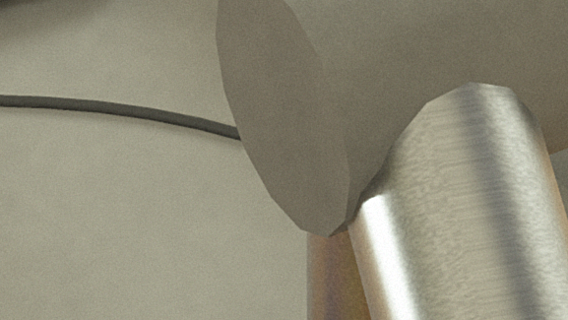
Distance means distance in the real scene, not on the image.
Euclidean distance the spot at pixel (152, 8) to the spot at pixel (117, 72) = 5.2 centimeters.
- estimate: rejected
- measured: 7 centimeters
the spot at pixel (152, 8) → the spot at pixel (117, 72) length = 7 centimeters.
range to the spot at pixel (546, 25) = 92.4 centimeters.
